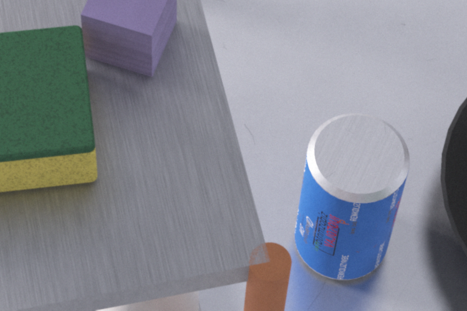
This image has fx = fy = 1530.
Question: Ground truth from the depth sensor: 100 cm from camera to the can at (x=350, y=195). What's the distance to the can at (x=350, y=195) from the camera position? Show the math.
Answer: Distance from the camera = 100.0 cm (from the question)
Answer: 100.0 cm
